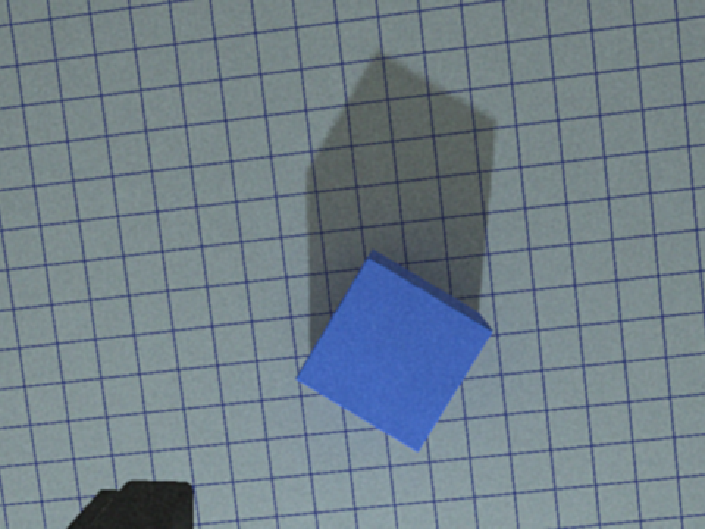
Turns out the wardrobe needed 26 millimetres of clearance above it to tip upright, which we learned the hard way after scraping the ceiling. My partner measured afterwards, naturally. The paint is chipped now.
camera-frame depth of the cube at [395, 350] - 238 millimetres.
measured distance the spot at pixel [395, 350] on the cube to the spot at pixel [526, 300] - 62 millimetres.
